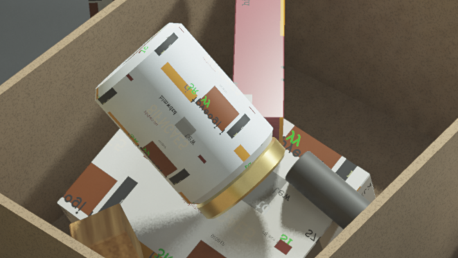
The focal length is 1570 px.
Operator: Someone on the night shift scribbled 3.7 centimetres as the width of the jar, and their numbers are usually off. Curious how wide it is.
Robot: approximately 8.2 centimetres
